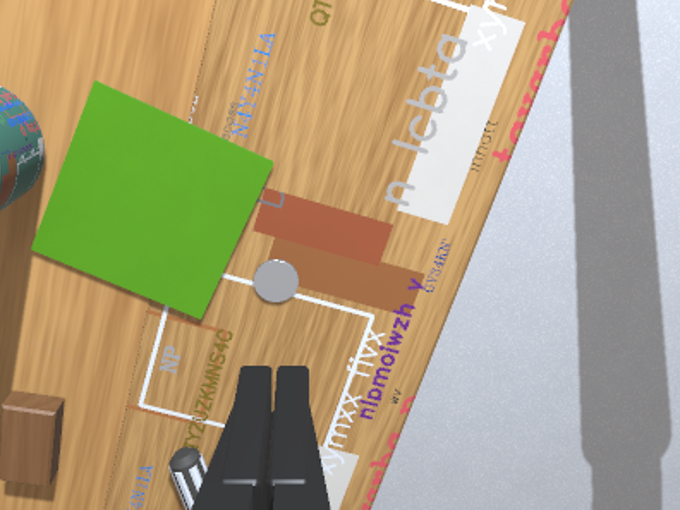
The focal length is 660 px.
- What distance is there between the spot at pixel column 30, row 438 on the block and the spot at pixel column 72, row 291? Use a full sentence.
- From the spot at pixel column 30, row 438 on the block to the spot at pixel column 72, row 291 it is 7.1 cm.
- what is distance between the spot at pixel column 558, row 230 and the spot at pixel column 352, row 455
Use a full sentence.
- As the crow flies, the spot at pixel column 558, row 230 to the spot at pixel column 352, row 455 is 81.2 cm.
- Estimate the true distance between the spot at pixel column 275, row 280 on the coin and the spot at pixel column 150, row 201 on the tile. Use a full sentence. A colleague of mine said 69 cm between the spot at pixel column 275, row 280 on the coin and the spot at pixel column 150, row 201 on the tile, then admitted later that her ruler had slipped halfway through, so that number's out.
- From the spot at pixel column 275, row 280 on the coin to the spot at pixel column 150, row 201 on the tile it is 6.5 cm.
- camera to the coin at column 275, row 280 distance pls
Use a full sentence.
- In camera coordinates, the coin at column 275, row 280 has a depth of 29.5 cm.
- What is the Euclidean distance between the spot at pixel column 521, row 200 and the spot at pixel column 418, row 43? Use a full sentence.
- Between the spot at pixel column 521, row 200 and the spot at pixel column 418, row 43, the distance is 80.9 cm.
